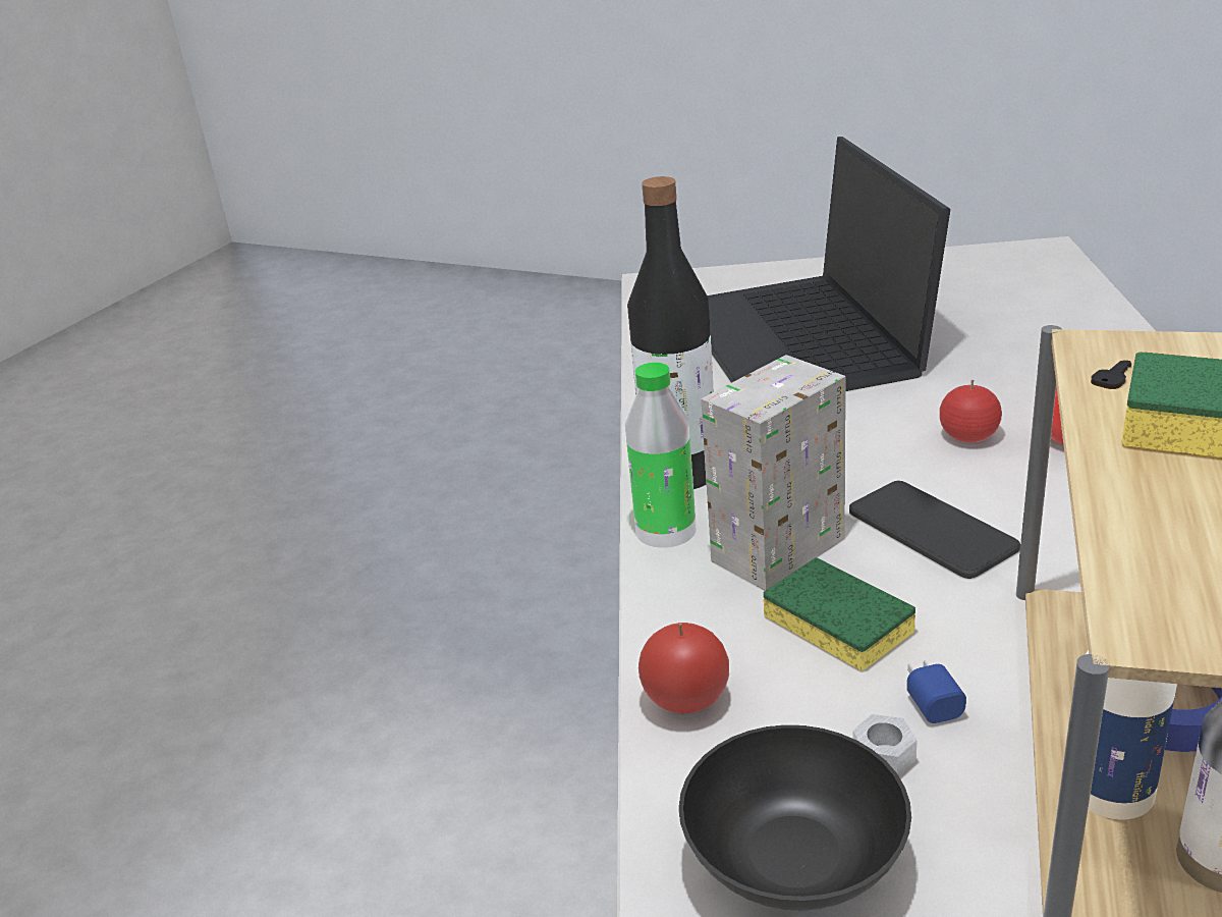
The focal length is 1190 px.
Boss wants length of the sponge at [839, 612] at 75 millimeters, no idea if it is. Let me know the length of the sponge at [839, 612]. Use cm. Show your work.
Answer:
Distance from the camera ≈ 96.2 cm
Edge pixels: (776, 582), (898, 643)
Apparent size = √((898 - 776)² + (643 - 582)²) = 136 px
True size = distance from the camera × apparent size / focal length = 96.2 × 136 / 1190 = 11.0 cm
